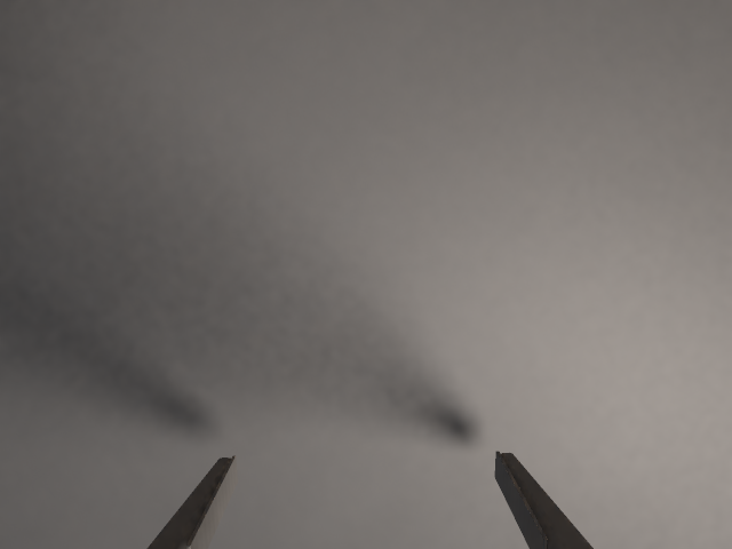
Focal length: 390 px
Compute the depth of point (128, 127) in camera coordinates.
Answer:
Roughly 13.9 centimetres.
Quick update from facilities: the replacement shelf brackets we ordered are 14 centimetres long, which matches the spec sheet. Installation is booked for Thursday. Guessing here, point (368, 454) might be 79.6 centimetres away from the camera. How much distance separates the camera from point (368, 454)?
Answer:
Roughly 15.8 centimetres.
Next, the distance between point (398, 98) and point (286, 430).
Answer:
Roughly 13.2 centimetres.
